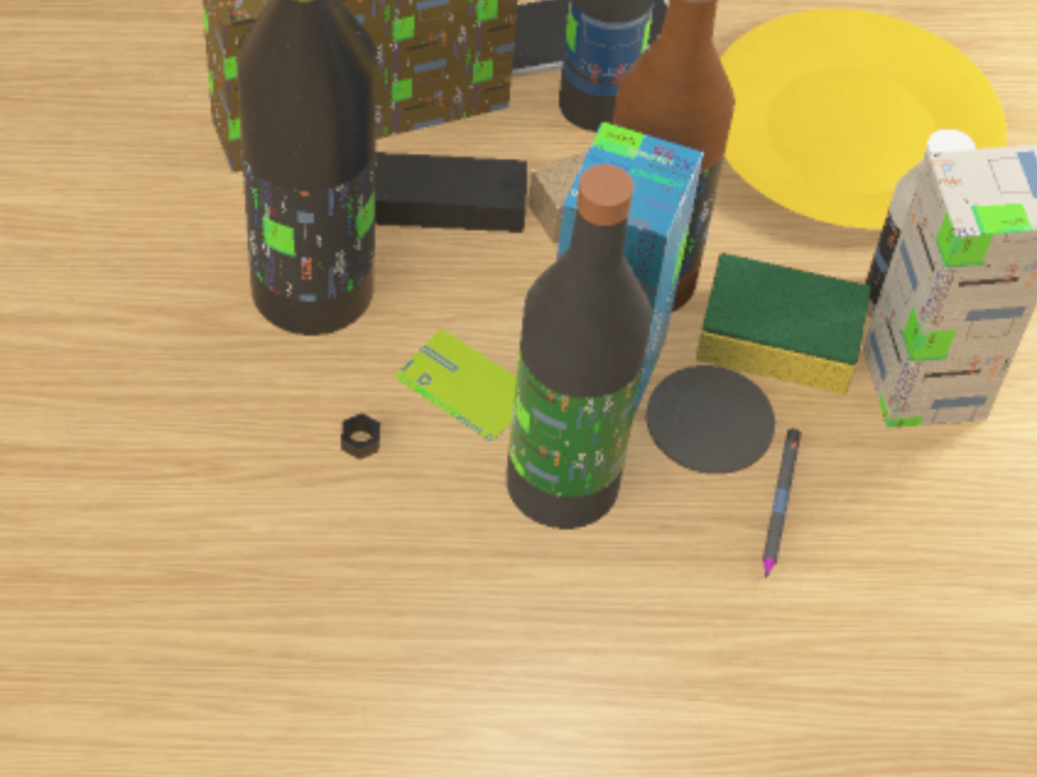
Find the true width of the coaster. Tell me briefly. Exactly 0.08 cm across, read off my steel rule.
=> It looks closer to 0.08 m, so I'd double-check that 0.08 cm.
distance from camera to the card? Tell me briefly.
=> 1.43 m from the camera.
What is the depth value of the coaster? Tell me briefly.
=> 1.41 m or so.
